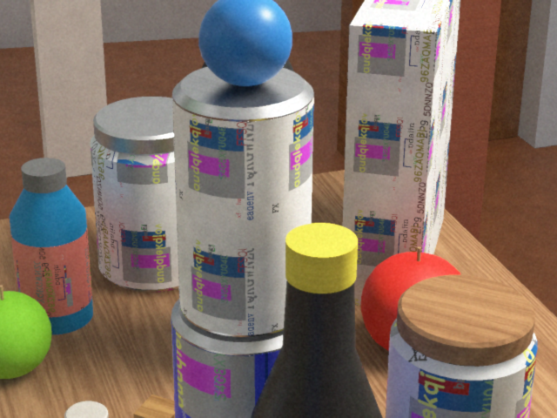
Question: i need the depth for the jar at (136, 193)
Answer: About 86.3 centimeters

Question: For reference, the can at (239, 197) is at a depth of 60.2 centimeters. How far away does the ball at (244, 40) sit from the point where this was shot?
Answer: About 58 centimeters

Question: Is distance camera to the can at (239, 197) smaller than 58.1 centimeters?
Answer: No

